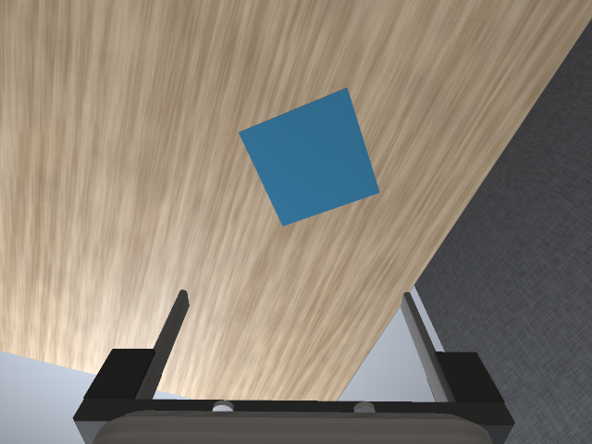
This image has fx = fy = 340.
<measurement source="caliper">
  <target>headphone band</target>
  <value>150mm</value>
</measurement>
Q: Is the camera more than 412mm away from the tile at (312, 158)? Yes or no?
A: no
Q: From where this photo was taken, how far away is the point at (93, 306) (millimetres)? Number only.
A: 419
